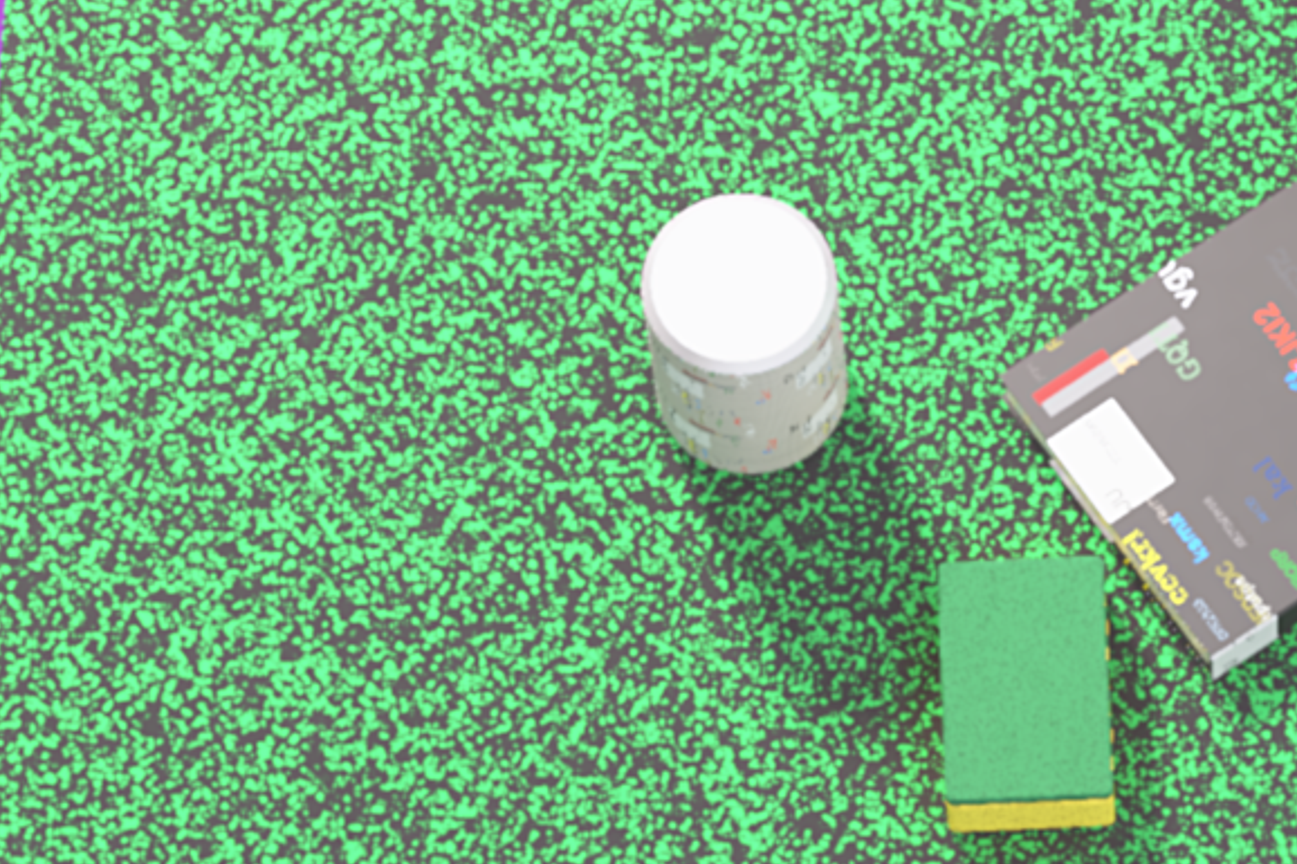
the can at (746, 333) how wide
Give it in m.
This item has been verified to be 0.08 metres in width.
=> The answer is 0.08 m.
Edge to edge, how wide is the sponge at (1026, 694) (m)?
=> 0.07 m
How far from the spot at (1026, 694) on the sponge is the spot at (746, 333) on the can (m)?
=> Straight line: 0.19 m.
